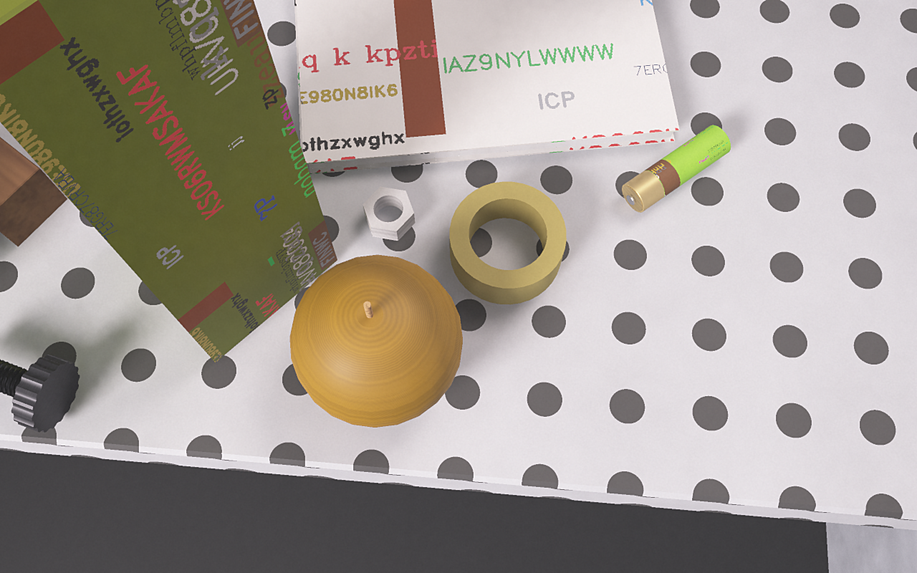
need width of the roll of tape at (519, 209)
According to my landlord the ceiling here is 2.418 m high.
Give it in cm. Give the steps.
Distance: about 36.8 cm
Endpoints: (450, 243), (565, 243)
Apparent size = 565 - 450 = 115 px
Focal length: about 910 px
True size = distance * apparent size / focal length = 36.8 * 115 / 910 = 4.7 cm
